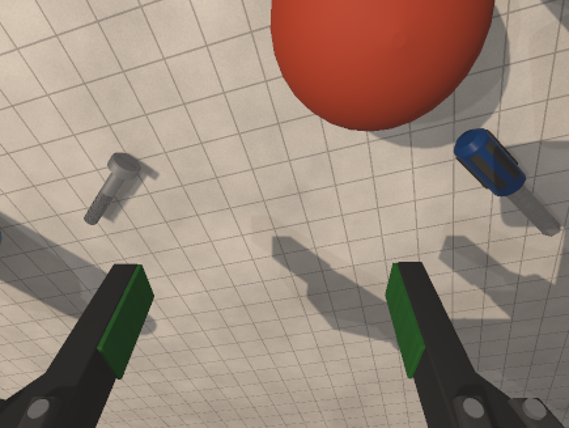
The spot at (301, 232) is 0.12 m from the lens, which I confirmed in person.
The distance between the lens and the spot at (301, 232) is 0.12 m.
